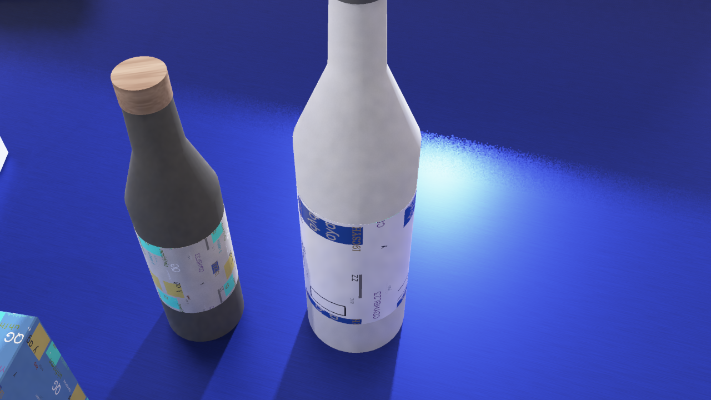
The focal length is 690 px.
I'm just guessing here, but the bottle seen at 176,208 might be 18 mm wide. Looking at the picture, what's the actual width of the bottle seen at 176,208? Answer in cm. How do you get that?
Distance ≈ 43.6 cm
Edge pixels: (129, 214), (218, 182)
Apparent size = √((218 - 129)² + (214 - 182)²) = 95 px
Real size = distance × apparent size / focal length = 43.6 × 95 / 690 = 6.0 cm
